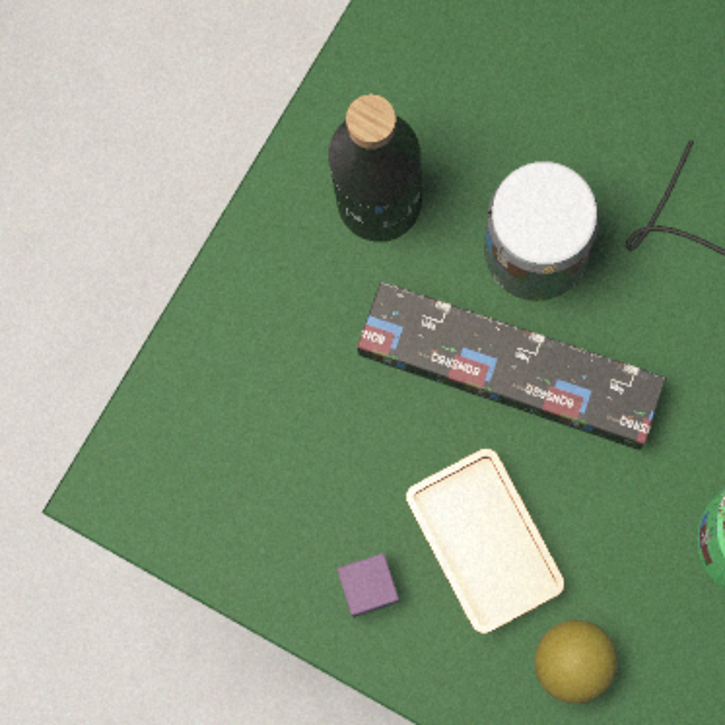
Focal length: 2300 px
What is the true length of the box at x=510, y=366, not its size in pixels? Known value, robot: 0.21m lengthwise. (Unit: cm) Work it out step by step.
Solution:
Actual span: about 21.0 cm (your figure)
So the length is 21.0 cm.
